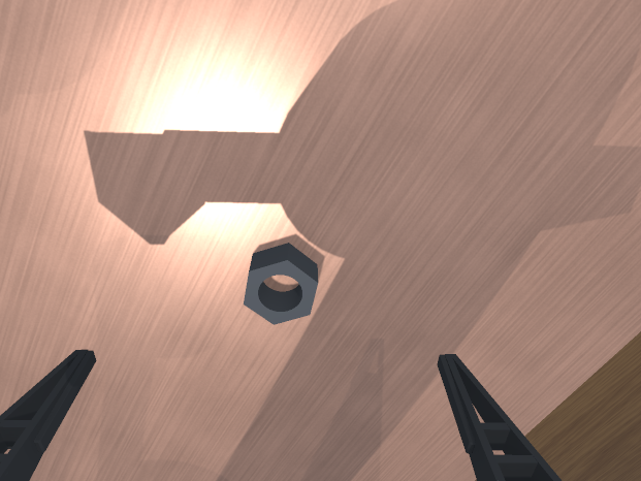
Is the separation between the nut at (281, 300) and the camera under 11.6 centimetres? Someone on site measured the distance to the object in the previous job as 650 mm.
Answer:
no
